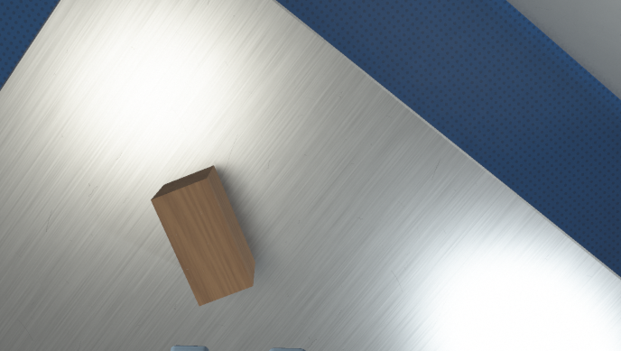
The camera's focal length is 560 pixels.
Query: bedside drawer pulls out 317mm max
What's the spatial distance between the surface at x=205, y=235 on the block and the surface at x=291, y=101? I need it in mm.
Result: Approximately 128mm.
